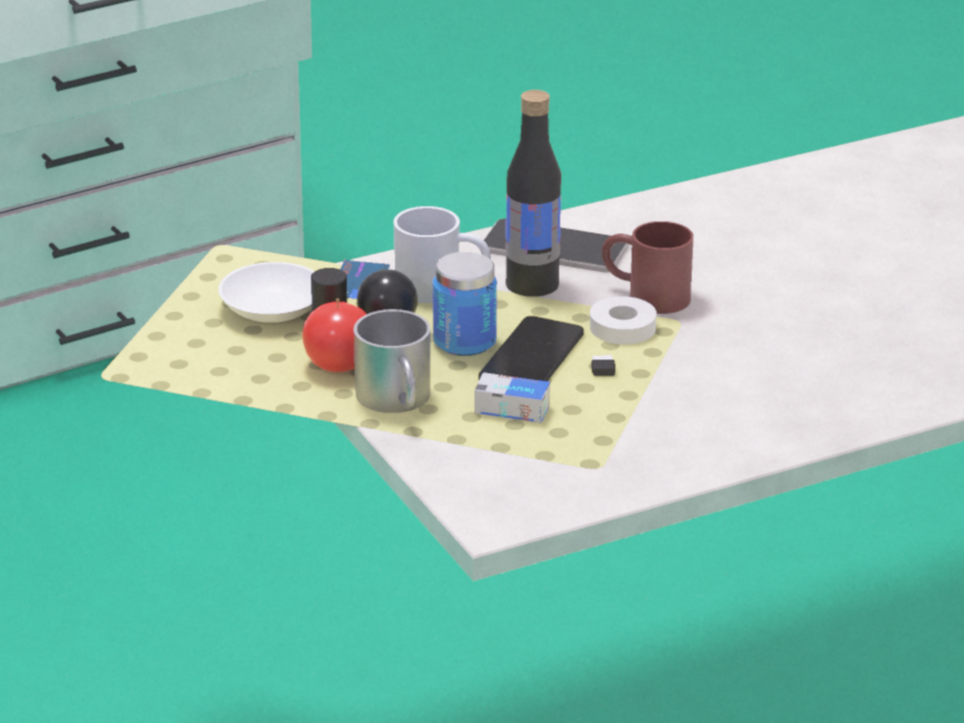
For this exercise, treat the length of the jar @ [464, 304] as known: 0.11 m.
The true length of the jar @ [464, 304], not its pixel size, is 0.11 m.
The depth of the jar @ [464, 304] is 2.97 m.
